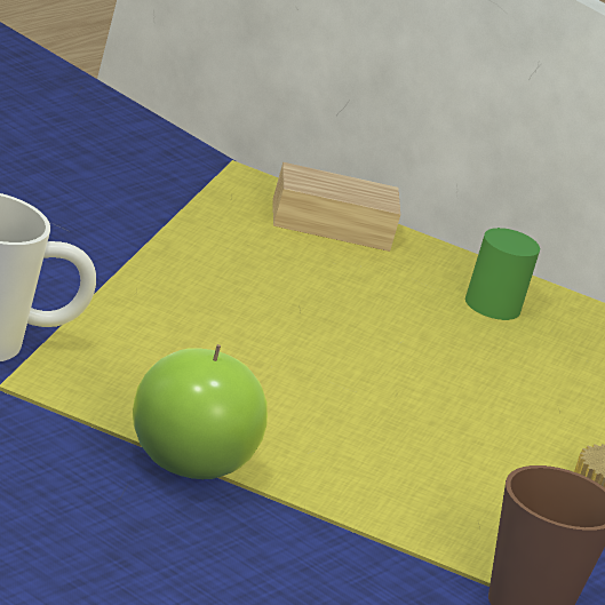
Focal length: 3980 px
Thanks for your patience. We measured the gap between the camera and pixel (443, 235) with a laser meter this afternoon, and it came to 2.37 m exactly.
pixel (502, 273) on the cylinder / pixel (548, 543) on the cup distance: 0.31 m
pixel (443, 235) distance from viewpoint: 2.37 m
